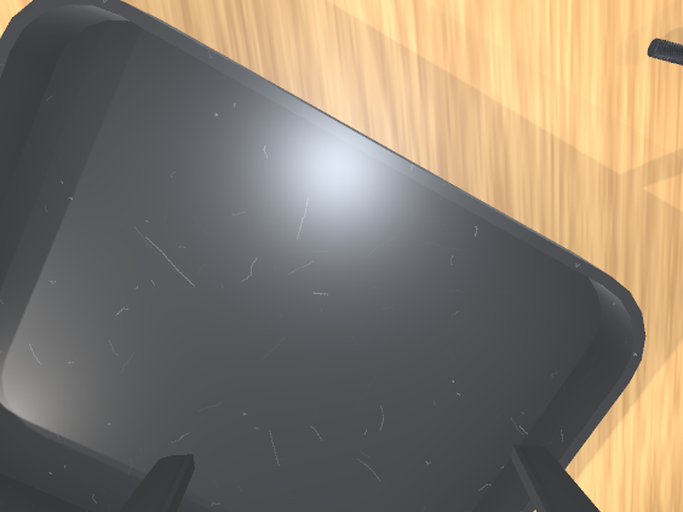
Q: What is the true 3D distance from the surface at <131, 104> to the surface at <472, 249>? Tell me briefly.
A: ~129 mm
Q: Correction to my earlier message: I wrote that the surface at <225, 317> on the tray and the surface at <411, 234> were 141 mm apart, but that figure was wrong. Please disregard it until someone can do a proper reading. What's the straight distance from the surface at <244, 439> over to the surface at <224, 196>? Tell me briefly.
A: Roughly 98 mm.
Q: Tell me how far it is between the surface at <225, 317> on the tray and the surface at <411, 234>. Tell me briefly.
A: Around 76 mm.
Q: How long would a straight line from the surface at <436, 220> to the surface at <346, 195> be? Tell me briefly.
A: Somewhere around 33 mm.
